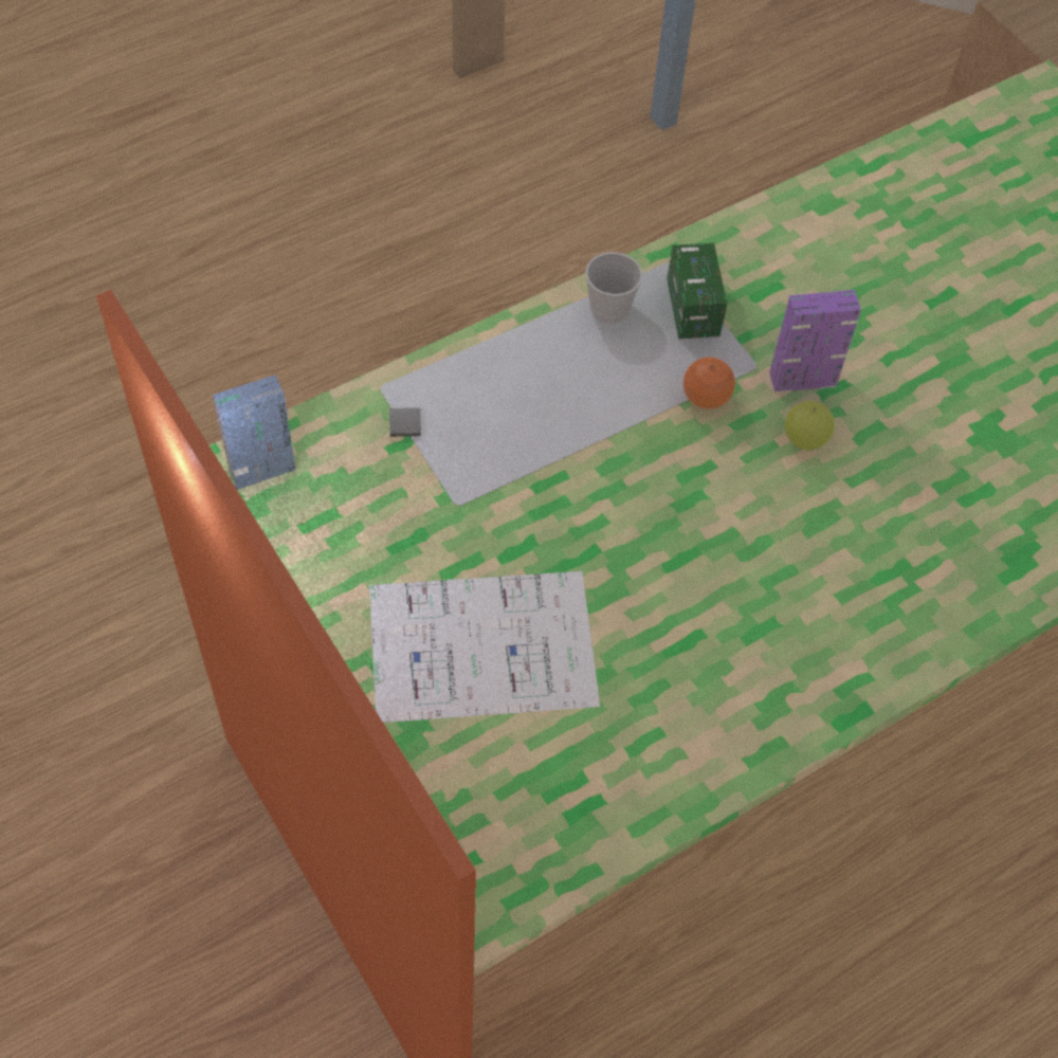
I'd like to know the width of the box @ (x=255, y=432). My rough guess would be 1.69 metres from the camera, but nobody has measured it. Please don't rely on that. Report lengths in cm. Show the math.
Distance from the camera ≈ 221.6 cm
Opposite edges: (222, 439), (288, 425)
Size in pixels = √((288 - 222)² + (439 - 425)²) = 67 px
Focal length ≈ 1610 px
Actual size = distance from the camera × size in pixels / focal length = 221.6 × 67 / 1610 = 9.2 cm
